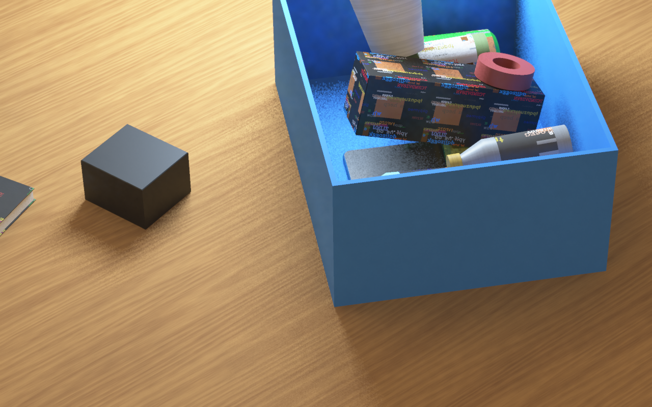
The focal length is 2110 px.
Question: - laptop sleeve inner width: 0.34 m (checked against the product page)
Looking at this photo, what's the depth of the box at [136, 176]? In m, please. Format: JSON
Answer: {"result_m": 2.32}

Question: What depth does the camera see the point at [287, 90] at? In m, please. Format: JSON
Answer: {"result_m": 2.43}

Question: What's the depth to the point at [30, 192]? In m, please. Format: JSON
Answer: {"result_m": 2.37}

